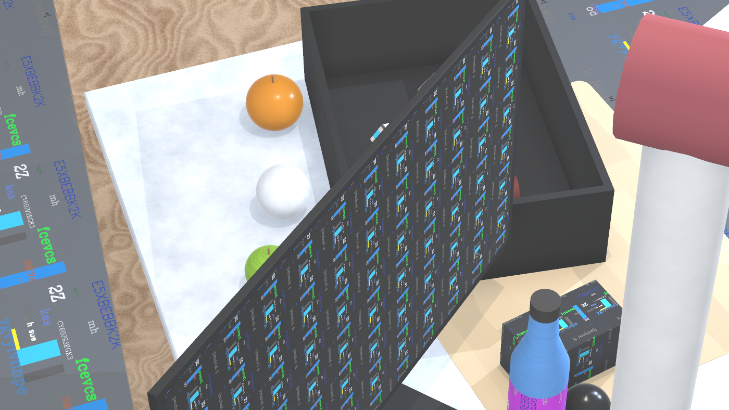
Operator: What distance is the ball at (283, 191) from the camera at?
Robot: It's roughly 1930 millimeters from the lens.
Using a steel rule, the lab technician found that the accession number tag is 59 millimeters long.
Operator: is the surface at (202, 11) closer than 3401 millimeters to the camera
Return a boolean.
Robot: true
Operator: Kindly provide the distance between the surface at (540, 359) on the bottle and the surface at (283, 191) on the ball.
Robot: roughly 460 millimeters
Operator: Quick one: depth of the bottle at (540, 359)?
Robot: Estimated at 1600 millimeters.
